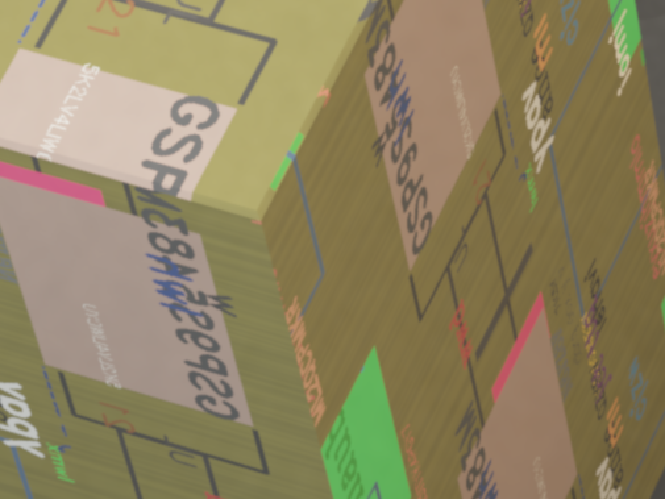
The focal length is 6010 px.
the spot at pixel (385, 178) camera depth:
0.79 m
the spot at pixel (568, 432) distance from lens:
0.89 m
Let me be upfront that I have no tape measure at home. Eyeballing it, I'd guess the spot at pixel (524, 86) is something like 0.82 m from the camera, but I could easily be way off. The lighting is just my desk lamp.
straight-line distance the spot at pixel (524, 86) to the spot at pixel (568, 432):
0.08 m
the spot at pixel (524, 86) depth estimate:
0.83 m
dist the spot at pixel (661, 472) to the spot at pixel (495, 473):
0.08 m
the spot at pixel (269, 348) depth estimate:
0.77 m
